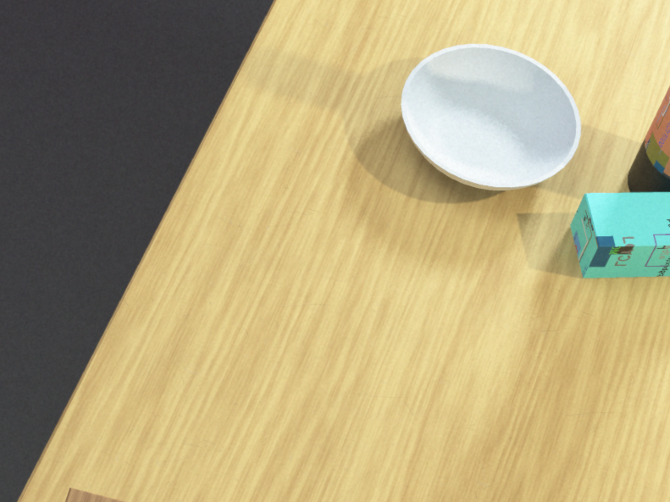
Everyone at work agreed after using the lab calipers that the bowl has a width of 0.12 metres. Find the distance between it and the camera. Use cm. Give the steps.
Physical size ≈ 12.0 cm (as stated)
Edge pixels: (403, 88), (577, 146)
Size in pixels = √((577 − 403)² + (146 − 88)²) = 183 px
Focal length ≈ 1850 px
Depth = focal length × physical size ÷ size in pixels = 1850 × 12.0 ÷ 183 = 121.3 cm
